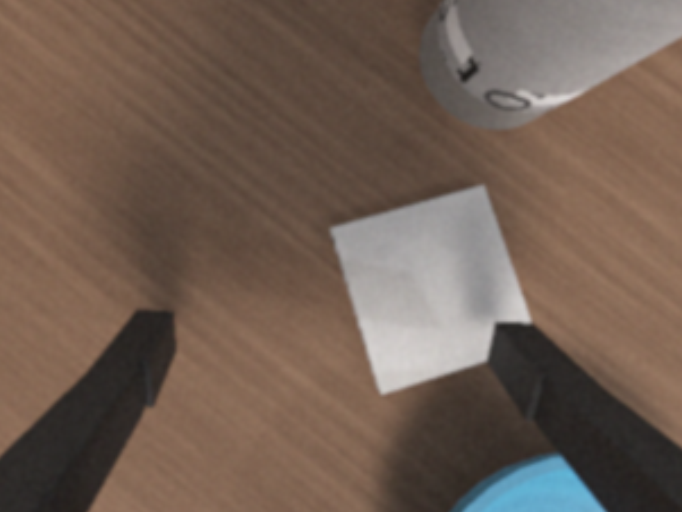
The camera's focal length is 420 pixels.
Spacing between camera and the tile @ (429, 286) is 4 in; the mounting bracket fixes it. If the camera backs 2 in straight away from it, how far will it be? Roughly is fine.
6 in

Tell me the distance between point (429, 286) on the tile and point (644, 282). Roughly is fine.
2 in

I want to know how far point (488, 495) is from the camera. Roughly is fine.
3 in

